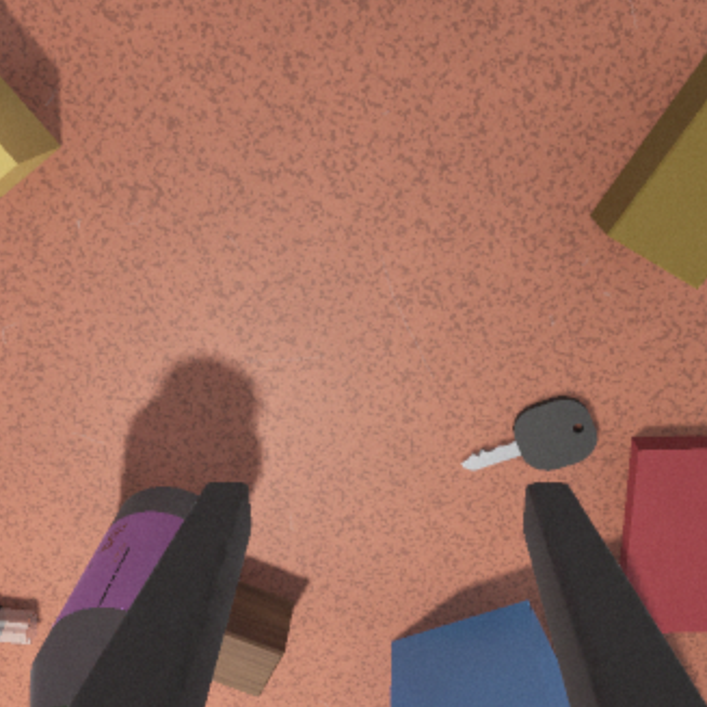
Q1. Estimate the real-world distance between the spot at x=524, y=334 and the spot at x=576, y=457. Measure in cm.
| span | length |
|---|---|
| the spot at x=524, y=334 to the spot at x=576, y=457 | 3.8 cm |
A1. 3.8 cm.

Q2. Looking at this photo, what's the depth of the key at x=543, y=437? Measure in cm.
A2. ~18.6 cm.

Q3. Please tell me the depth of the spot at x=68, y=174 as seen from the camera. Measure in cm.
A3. ~16.5 cm.

